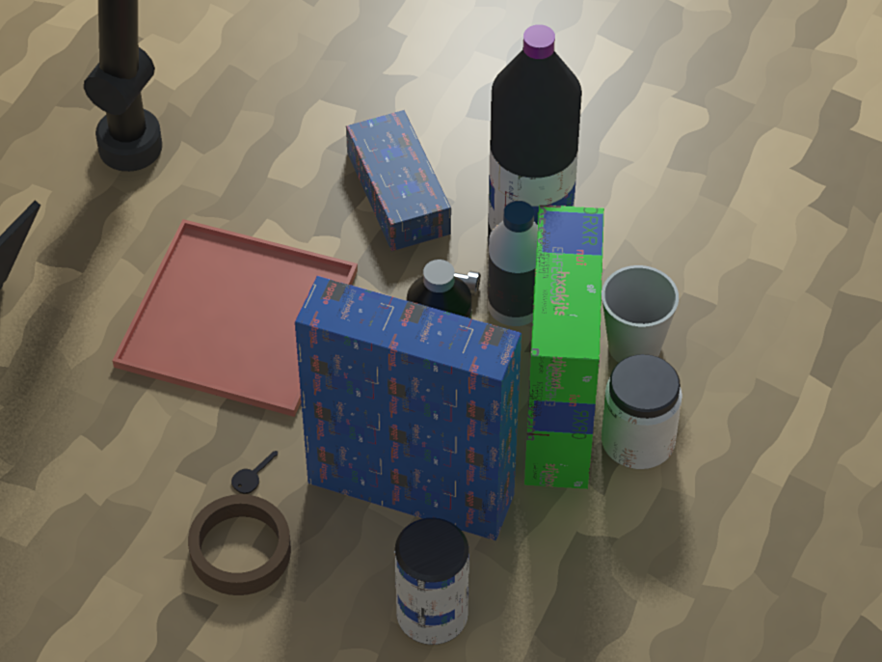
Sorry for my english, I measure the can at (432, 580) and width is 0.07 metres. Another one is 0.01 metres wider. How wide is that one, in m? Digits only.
0.08
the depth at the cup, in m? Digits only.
2.56
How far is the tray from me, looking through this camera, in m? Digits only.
2.61
